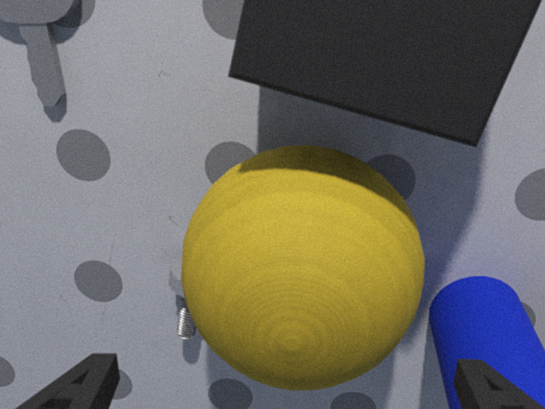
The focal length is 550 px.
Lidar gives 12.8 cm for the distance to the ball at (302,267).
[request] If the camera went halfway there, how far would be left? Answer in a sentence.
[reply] Going by the figure you gave, it's 6.4 cm.
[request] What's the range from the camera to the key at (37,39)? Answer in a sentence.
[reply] The distance from the camera to the key at (37,39) is 17.6 cm.
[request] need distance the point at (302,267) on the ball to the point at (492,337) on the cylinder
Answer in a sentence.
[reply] Measured point to point, the point at (302,267) on the ball and the point at (492,337) on the cylinder are 7.9 cm apart.
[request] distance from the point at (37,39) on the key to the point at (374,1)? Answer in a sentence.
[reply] The distance from the point at (37,39) on the key to the point at (374,1) is 11.6 cm.
